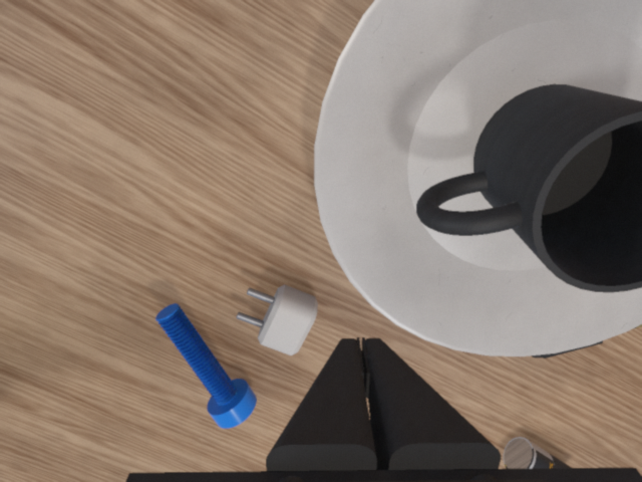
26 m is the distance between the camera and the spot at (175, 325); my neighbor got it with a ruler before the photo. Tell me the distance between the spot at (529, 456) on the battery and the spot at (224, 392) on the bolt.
Somewhere around 21.3 centimeters.
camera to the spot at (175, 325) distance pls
About 25.8 centimeters, going by the photo. Is 26 m a typo?
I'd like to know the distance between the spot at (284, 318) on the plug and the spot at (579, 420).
22.8 centimeters or so.
